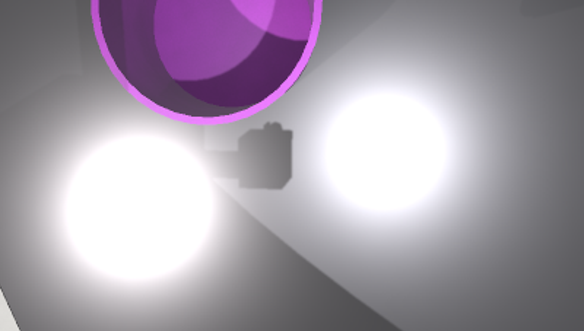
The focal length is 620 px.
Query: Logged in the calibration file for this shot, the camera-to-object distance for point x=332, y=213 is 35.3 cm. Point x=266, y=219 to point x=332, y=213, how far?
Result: Straight line: 3.7 cm.
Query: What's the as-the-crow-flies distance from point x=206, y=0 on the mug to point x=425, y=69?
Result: I get 12.1 cm.
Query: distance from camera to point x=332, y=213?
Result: According to the information above, 35.3 cm.
